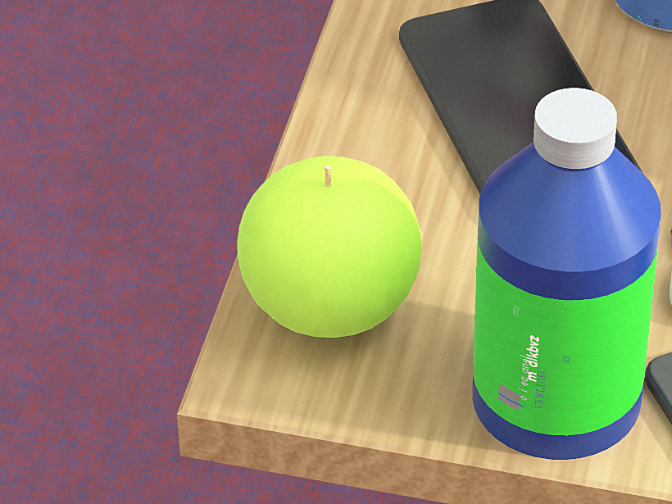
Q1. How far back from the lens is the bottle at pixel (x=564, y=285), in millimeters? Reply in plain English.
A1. Approximately 982 mm.

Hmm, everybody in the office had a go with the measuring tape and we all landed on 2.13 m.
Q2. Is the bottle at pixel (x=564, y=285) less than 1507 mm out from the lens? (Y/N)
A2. N

